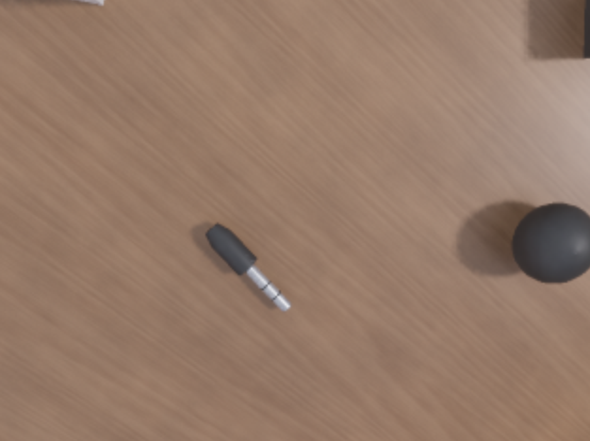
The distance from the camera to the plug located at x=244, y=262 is 27.5 cm.
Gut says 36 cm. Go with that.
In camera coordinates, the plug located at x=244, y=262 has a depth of 27.5 cm.
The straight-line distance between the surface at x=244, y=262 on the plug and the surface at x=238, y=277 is 1.7 cm.
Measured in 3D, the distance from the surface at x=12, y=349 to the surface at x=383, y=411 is 20.3 cm.
